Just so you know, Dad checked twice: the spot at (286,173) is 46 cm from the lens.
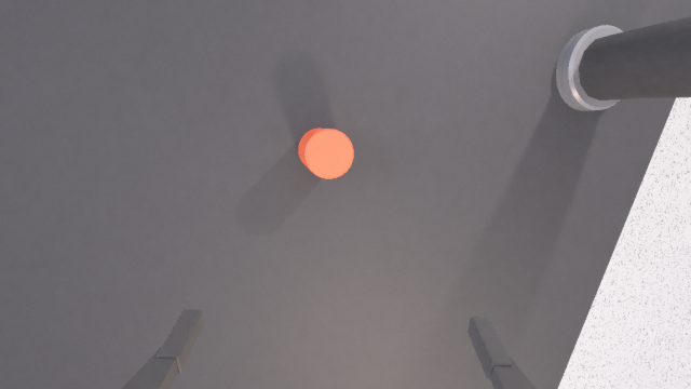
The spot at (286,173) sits 46 cm from the camera.
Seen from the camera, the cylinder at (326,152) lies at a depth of 39 cm.
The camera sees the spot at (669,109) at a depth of 58 cm.
